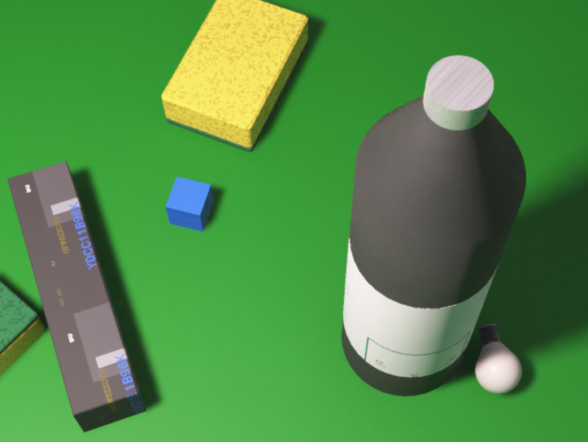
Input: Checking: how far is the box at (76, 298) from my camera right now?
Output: 72.9 cm.
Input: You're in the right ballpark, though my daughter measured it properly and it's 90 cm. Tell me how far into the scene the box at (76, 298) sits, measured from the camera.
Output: 90 cm.
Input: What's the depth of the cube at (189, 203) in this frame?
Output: 96 cm.
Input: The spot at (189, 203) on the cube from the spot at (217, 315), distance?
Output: 10.3 cm.
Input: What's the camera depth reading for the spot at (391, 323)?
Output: 77.6 cm.
